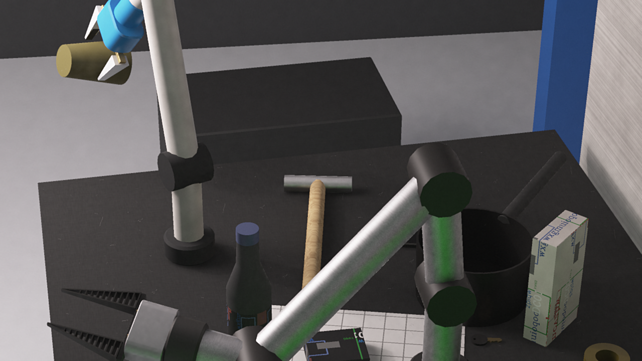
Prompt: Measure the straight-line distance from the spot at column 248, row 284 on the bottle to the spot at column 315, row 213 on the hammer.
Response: Approx. 0.41 meters.

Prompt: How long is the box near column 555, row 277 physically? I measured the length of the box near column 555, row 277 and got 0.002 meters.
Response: I think there's been a mix-up: it looks like 0.19 meters, not 0.002 meters.

